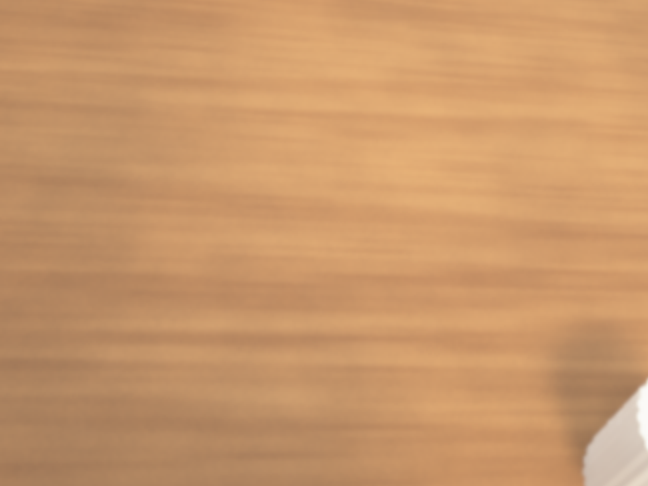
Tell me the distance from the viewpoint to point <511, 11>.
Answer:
Point <511, 11> sits 24.8 cm from the camera.
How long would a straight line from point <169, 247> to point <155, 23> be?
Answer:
From point <169, 247> to point <155, 23> it is 7.7 cm.
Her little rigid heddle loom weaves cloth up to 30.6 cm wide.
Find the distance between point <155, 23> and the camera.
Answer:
Point <155, 23> sits 23.2 cm from the camera.
